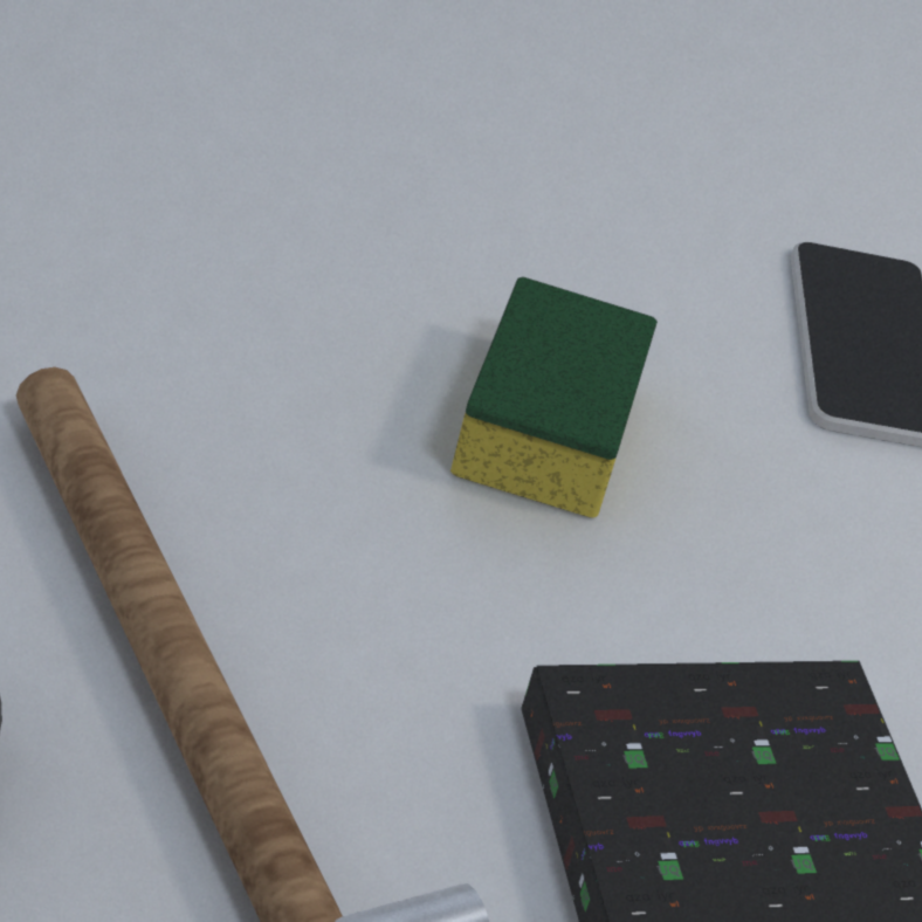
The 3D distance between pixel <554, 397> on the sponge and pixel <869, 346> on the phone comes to 205 millimetres.
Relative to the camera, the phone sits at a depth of 1083 millimetres.
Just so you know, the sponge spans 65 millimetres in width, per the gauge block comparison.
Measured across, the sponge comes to 65 millimetres.
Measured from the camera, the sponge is 946 millimetres away.
